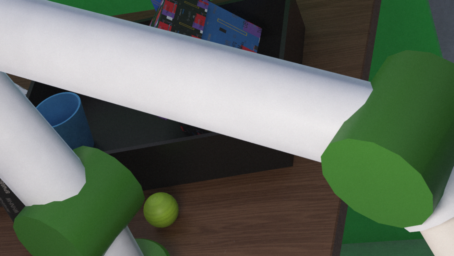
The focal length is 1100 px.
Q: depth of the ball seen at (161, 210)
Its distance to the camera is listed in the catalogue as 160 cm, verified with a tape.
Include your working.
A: Distance from the camera = 160.0 cm (given)
So the depth is 160.0 cm.
